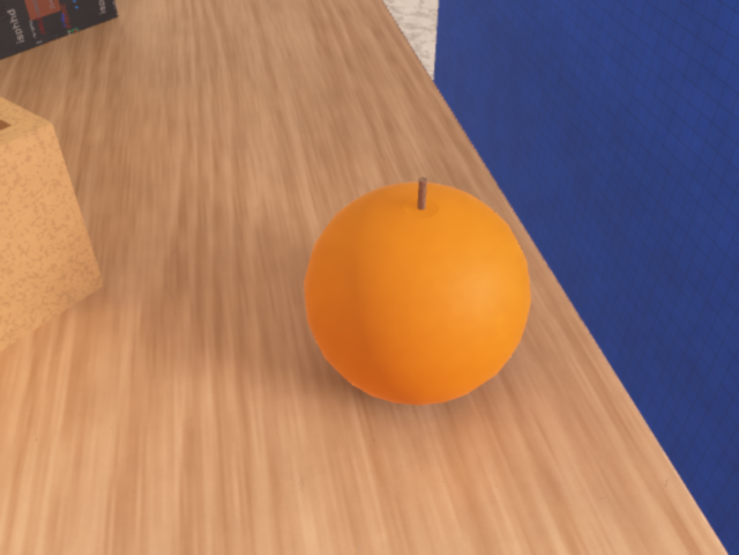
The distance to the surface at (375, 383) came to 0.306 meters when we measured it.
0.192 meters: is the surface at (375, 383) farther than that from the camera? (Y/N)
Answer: Y
